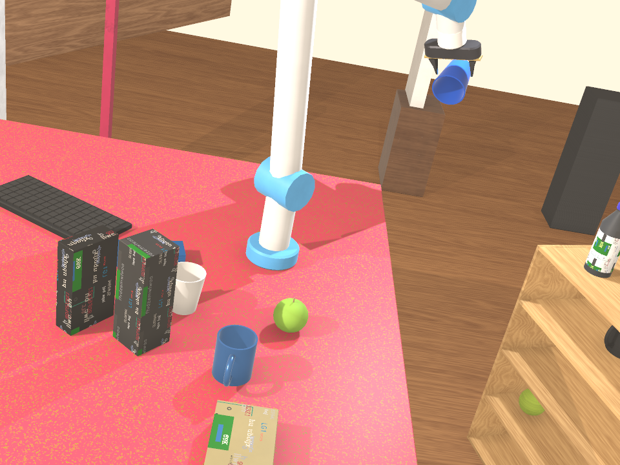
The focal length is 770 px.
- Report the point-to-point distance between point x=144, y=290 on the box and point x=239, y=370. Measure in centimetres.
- 19.9 cm
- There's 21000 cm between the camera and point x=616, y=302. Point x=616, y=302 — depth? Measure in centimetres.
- It looks closer to 184.5 cm, so I'd double-check that 21000 cm.
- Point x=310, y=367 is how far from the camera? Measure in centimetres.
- 134.5 cm
